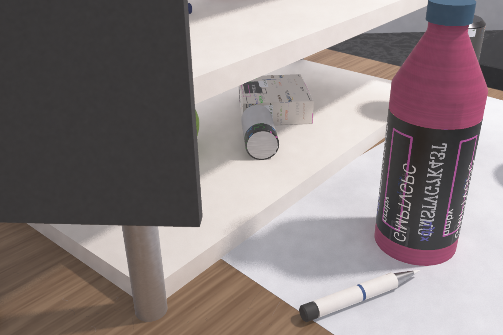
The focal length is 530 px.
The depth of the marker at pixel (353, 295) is 364 mm.
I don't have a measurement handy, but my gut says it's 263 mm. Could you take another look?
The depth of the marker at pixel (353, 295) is 364 mm.
